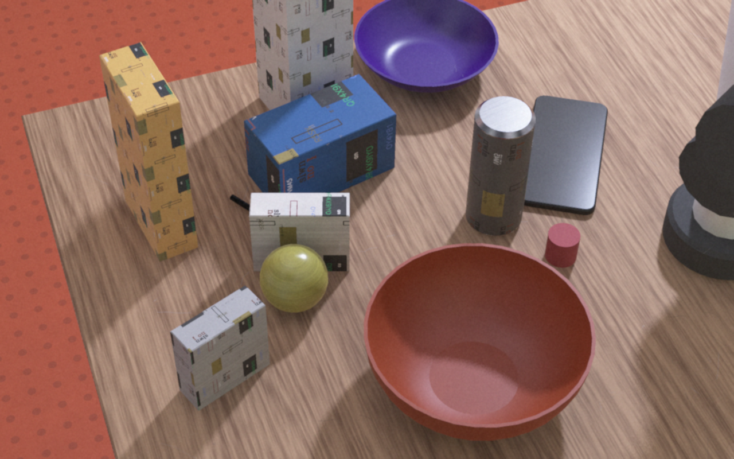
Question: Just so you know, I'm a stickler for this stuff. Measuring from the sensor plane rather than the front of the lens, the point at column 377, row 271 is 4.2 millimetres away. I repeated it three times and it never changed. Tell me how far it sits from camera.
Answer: About 1216 millimetres, going by the photo. Is 4.2 millimetres a typo?

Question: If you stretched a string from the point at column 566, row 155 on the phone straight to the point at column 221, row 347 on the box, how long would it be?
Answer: Around 423 millimetres, point to point.

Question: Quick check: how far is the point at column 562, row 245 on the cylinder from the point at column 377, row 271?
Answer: They're about 169 millimetres apart.

